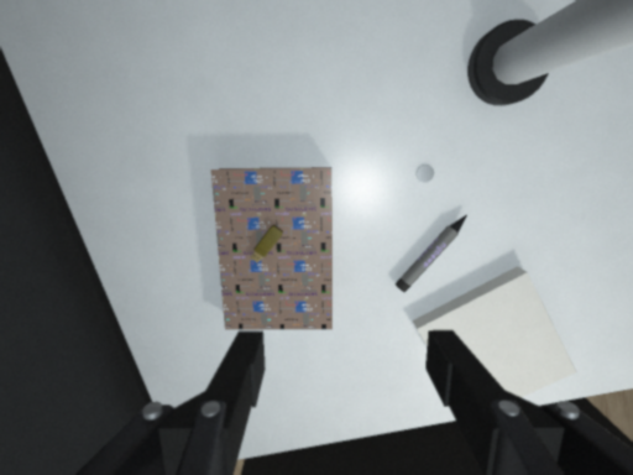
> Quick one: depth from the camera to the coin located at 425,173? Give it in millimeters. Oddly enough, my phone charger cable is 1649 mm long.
I'd say 434 mm.
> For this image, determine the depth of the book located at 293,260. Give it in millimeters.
Roughly 436 mm.
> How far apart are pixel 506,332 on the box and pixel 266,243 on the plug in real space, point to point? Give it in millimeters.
Just about 351 mm.
